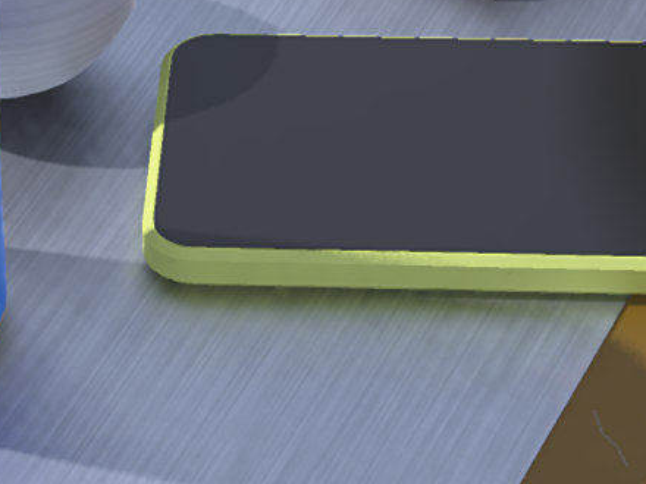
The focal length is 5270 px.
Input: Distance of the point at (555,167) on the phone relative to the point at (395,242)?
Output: 4 centimetres
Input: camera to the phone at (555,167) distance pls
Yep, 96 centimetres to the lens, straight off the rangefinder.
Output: 96 centimetres
